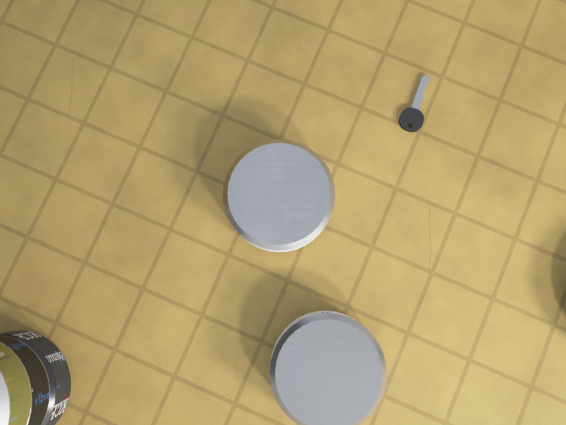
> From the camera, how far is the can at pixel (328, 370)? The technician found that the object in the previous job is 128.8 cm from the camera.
37.2 cm
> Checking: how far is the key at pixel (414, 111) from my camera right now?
42.7 cm
